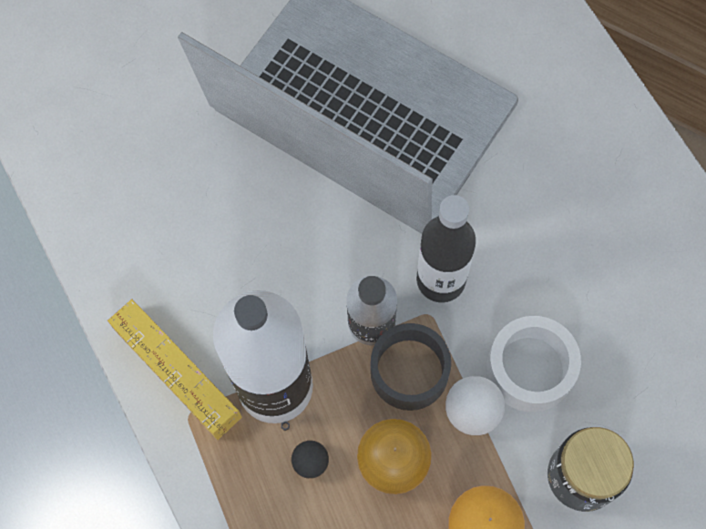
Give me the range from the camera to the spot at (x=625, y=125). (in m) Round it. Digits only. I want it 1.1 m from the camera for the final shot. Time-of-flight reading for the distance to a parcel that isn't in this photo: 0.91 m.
1.5
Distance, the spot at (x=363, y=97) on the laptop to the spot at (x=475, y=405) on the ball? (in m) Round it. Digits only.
0.4
